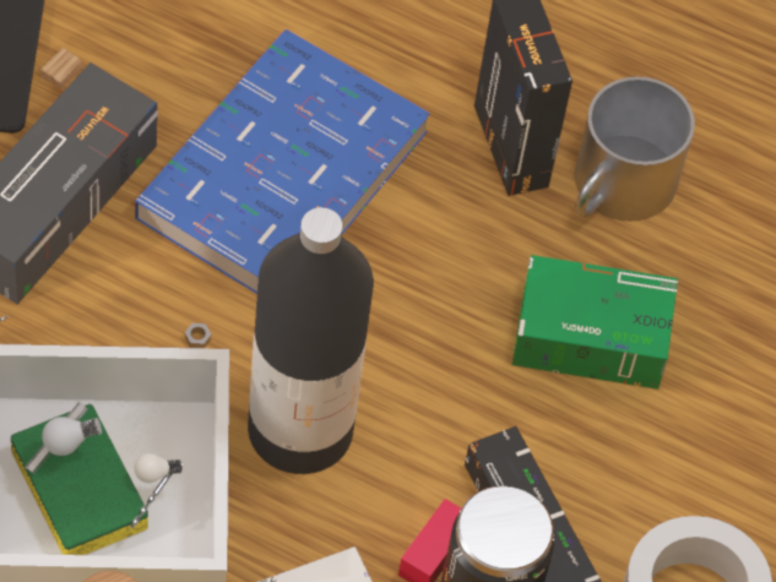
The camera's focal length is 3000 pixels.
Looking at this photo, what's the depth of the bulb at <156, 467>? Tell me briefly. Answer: The bulb at <156, 467> is at a depth of 2.41 metres.
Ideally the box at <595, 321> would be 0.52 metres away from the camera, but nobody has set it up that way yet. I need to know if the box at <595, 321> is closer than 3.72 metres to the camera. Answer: Yes
